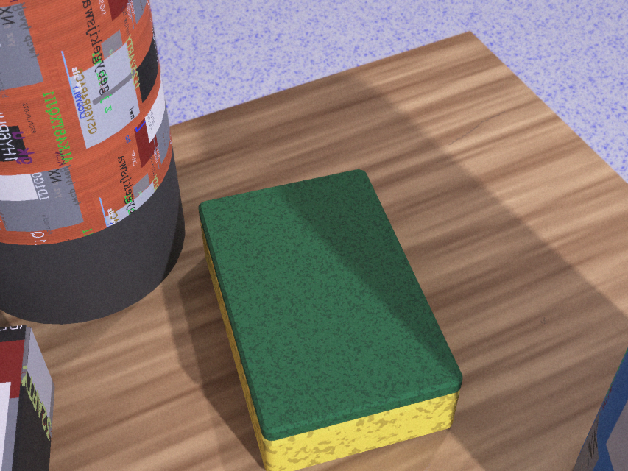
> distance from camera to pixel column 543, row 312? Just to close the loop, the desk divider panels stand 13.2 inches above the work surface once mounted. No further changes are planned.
about 11.8 inches
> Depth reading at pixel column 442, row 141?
about 14 inches
